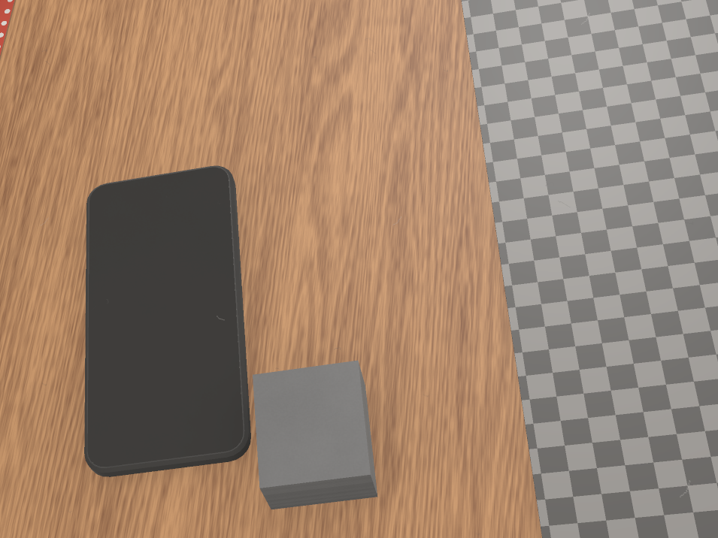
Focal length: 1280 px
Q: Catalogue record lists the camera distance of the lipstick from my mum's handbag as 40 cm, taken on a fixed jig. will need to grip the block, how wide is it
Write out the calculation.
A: Distance from the camera ≈ 50.4 cm
Endpoints: (256, 441), (369, 428)
Apparent span = √((369 − 256)² + (441 − 428)²) = 114 px
Real span = distance from the camera × apparent span / focal length = 50.4 × 114 / 1280 = 4.5 cm
